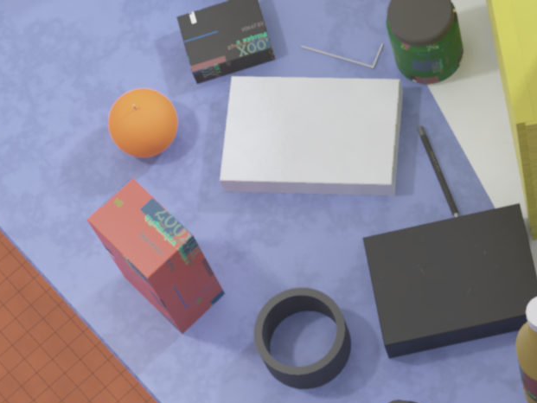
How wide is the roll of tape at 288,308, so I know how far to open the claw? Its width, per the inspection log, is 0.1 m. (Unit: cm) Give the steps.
Actual span = 10.0 cm (from the question)
There's nothing to calculate: the width is 10.0 cm.
